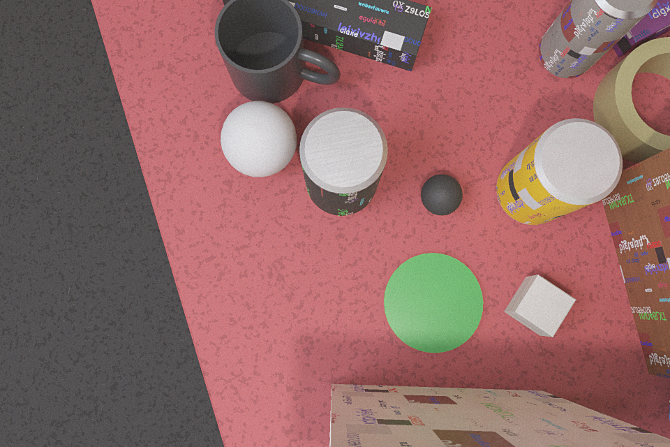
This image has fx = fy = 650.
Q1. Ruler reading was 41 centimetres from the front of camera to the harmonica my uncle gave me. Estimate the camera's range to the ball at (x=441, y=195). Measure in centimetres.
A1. 56.5 cm

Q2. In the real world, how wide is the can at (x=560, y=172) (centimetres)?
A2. 6.3 cm

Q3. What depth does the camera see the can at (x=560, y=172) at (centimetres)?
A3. 48 cm

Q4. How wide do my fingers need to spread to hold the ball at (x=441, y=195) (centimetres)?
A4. 3.6 cm

